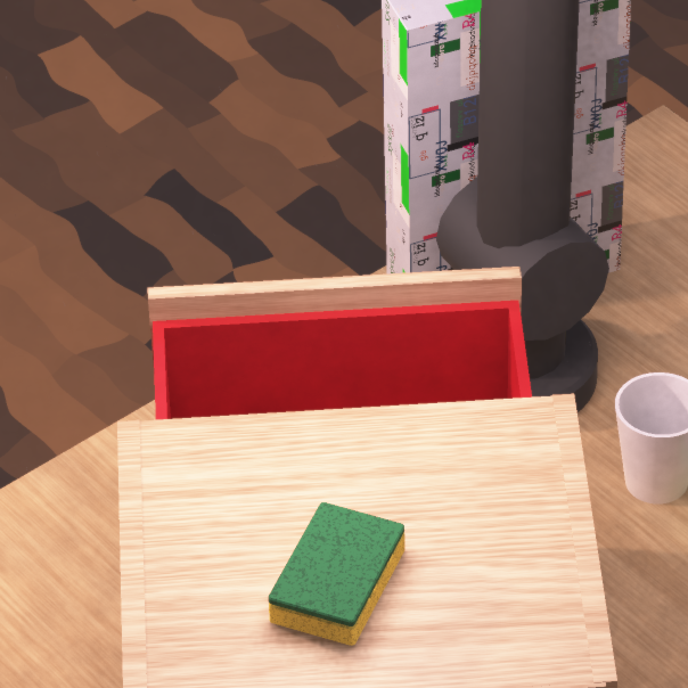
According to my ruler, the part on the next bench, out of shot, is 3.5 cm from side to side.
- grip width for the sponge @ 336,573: 6 cm
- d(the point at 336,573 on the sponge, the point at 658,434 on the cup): 56 cm
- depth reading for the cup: 288 cm
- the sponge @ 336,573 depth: 237 cm
